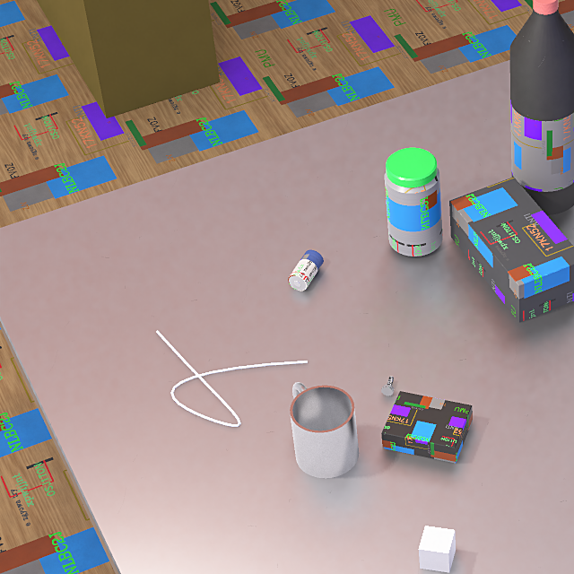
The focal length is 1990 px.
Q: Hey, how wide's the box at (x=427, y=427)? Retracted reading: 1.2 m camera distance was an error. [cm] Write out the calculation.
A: Depth ~ 227.9 cm
Opposite edges: (388, 418), (467, 435)
Size in pixels = sqrt((467 - 388)**2 + (435 - 418)**2) = 81 px
True size = depth * size in pixels / focal length = 227.9 * 81 / 1990 = 9.3 cm
